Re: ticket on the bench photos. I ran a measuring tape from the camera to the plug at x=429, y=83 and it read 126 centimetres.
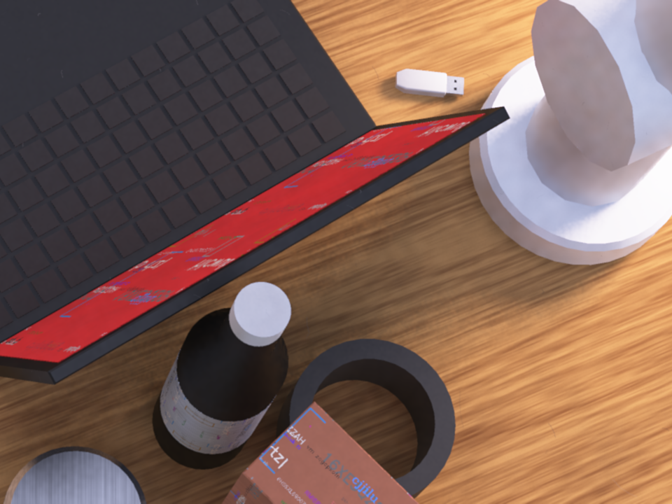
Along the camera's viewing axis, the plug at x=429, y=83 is 126 centimetres out.
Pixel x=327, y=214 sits 107 centimetres from the camera.
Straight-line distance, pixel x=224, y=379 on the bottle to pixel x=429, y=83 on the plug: 27 centimetres.
